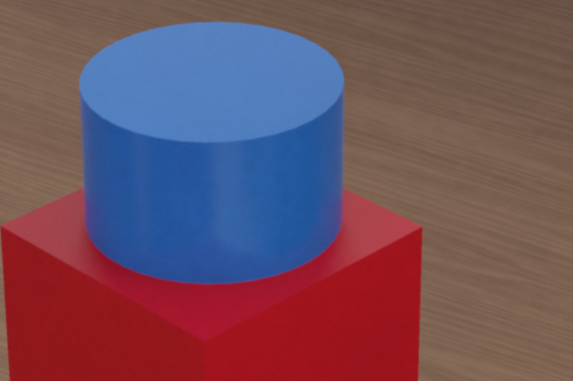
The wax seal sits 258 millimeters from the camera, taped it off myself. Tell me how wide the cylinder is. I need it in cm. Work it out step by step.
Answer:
Distance ≈ 38.4 cm
Edges: (82, 152), (342, 152)
Span in the image = 342 - 82 = 260 px
Focal length ≈ 2510 px
Real span = distance · span in the image / focal length = 38.4 · 260 / 2510 = 4.0 cm
